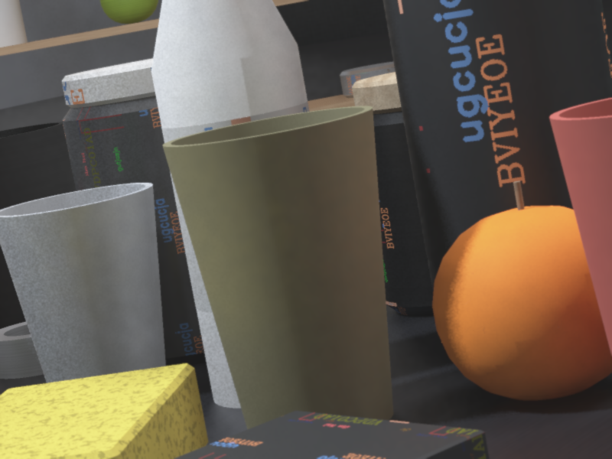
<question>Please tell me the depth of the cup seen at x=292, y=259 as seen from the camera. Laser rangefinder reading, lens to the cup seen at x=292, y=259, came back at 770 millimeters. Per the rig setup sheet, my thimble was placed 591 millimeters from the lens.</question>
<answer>770 millimeters</answer>
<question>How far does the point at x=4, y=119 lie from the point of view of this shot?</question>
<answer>4741 millimeters</answer>
